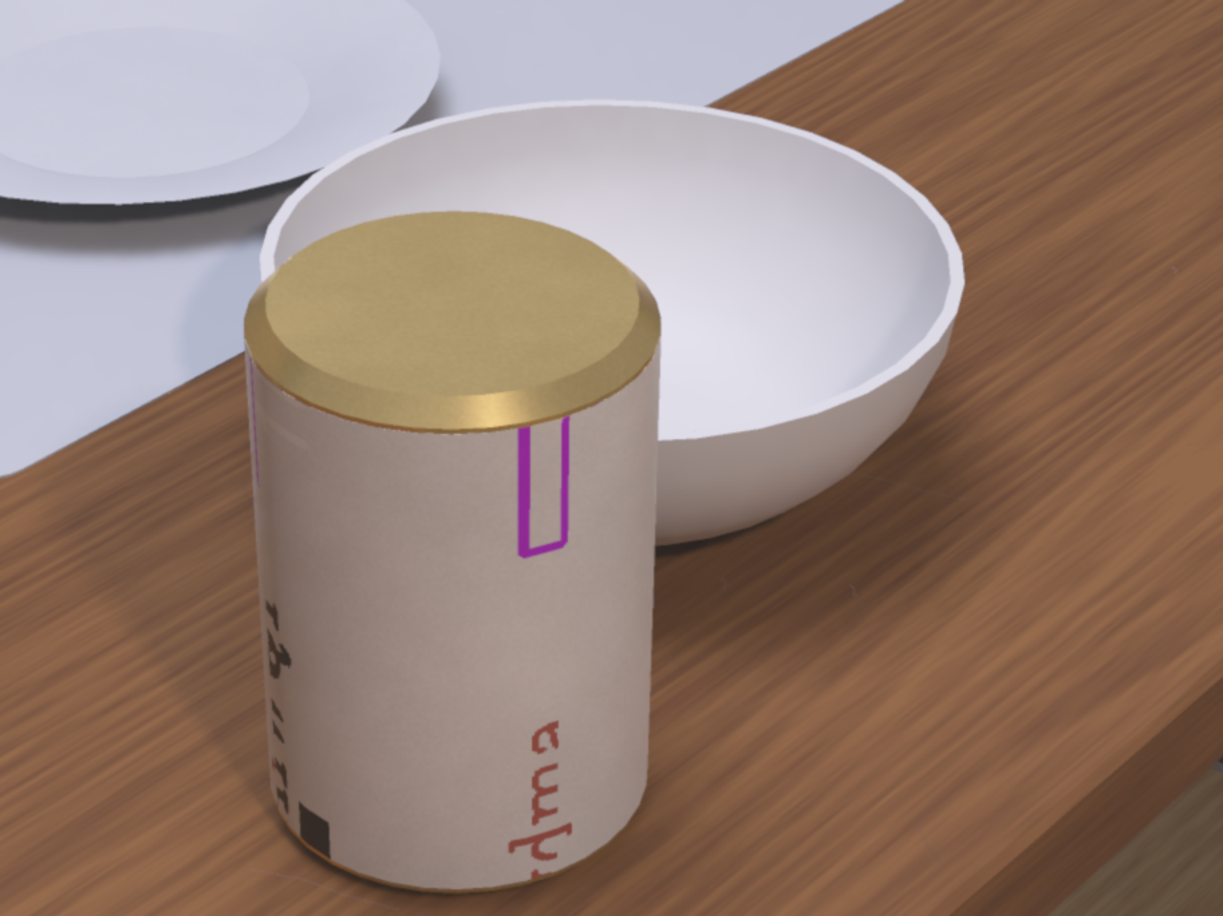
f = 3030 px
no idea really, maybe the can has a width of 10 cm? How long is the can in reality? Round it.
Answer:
About 13 cm
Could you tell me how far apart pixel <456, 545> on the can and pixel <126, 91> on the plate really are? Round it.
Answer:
About 36 cm
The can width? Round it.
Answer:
About 7 cm
